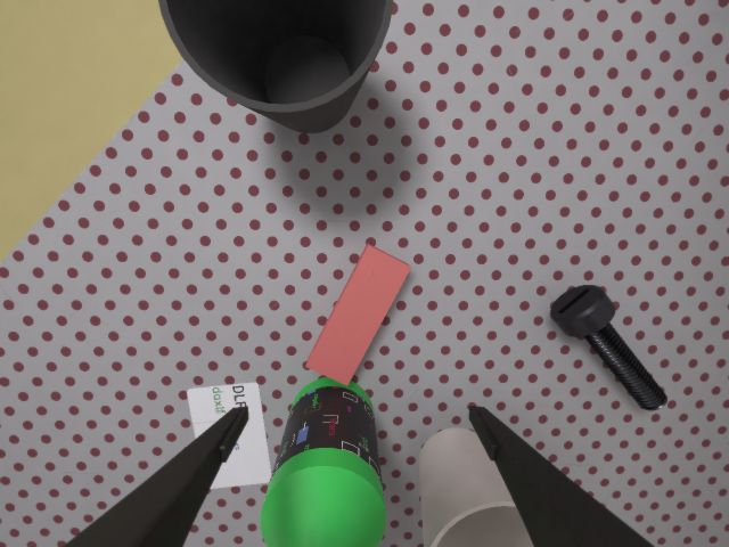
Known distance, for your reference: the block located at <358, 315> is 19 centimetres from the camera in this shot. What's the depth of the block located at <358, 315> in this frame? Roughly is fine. 19 centimetres.
